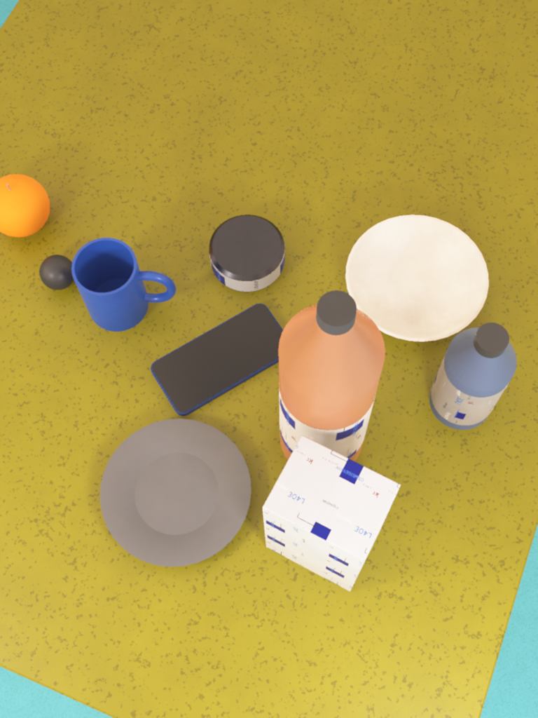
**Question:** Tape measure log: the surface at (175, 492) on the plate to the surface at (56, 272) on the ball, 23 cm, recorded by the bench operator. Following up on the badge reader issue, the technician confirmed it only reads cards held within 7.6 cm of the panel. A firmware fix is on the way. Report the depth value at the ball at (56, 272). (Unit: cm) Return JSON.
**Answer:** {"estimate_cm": 83}

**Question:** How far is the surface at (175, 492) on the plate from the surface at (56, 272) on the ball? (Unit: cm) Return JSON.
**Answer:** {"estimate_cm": 23}

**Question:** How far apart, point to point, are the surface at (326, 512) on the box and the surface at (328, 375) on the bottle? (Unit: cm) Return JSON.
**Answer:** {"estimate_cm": 10.2}

